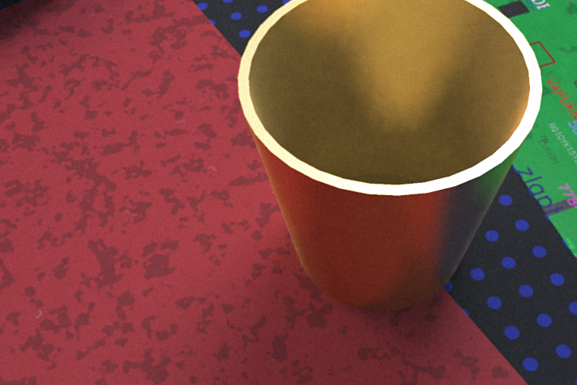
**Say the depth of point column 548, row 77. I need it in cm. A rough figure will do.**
~134 cm

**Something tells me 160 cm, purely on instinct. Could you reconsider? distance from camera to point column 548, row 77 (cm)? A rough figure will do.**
~134 cm

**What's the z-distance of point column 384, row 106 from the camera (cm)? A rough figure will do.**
~31 cm

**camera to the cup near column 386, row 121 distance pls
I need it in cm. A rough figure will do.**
~31 cm

